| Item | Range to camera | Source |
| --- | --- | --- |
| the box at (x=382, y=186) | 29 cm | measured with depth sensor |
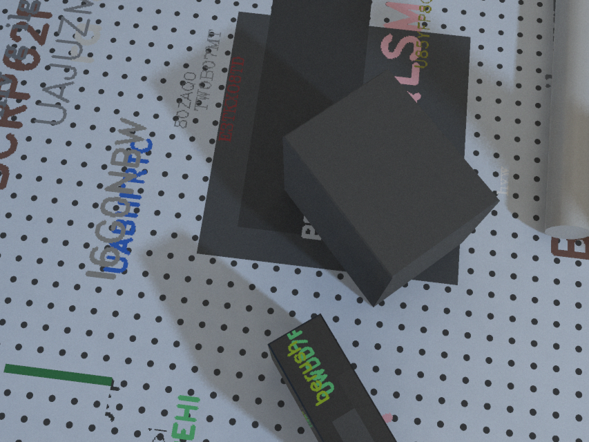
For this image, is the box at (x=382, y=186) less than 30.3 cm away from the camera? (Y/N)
Y
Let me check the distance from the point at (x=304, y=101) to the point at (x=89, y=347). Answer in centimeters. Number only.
17.6
